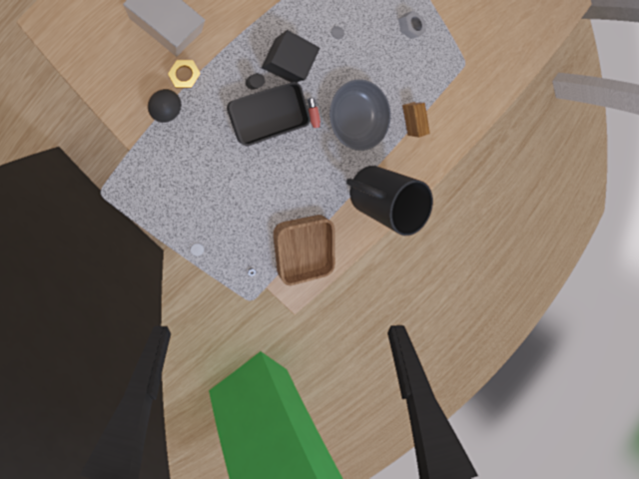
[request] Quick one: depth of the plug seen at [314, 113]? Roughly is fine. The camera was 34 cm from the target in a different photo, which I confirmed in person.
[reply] 38 cm.
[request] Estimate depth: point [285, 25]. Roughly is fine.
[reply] 33 cm.
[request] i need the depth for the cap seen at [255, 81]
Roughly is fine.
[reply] 32 cm.
